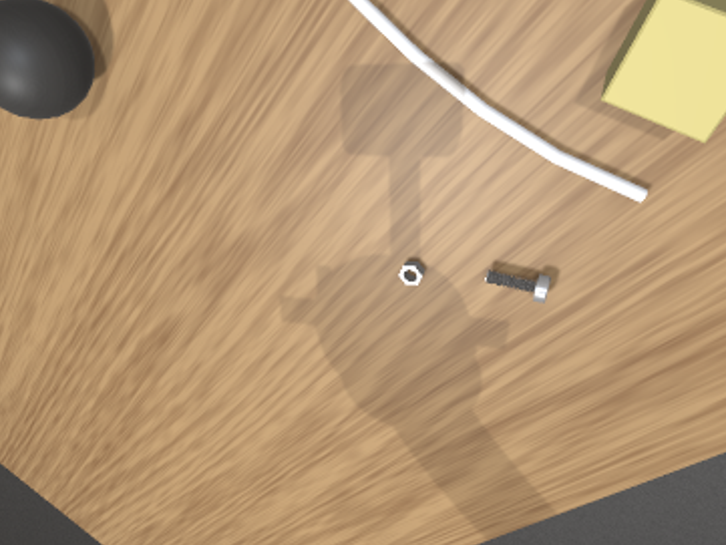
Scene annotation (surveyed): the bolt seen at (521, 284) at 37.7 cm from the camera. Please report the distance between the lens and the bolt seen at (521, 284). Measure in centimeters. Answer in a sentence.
It's 37.7 cm.

